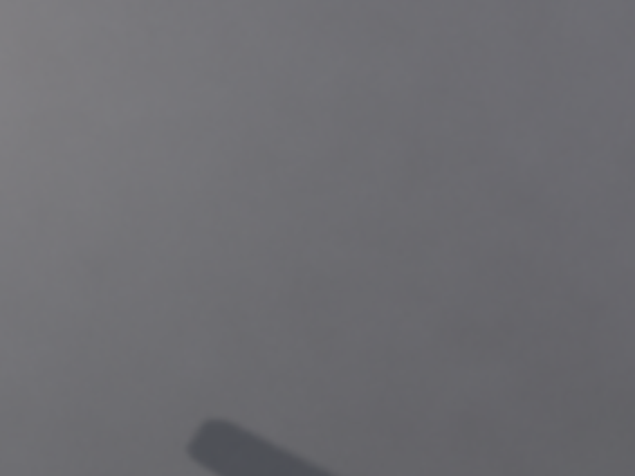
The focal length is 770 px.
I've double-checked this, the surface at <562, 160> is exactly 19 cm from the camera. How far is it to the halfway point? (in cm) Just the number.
9.5
